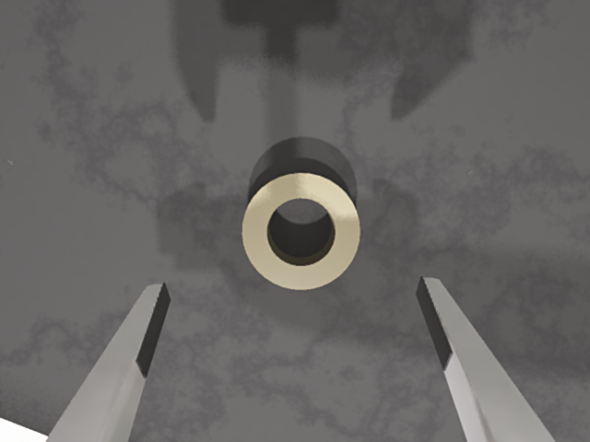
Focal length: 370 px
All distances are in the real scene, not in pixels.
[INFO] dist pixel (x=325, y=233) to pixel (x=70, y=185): 13 cm
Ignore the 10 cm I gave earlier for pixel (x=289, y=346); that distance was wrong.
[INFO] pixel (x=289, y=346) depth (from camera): 20 cm
